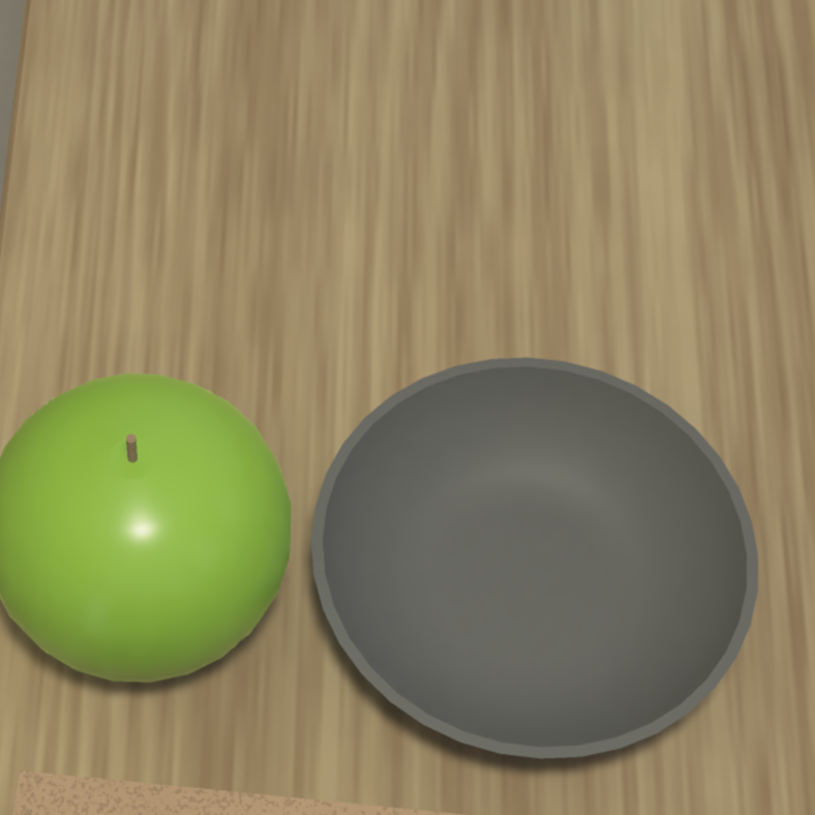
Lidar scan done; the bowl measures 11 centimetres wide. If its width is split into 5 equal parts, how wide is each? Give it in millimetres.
22
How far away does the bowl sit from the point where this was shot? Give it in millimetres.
579
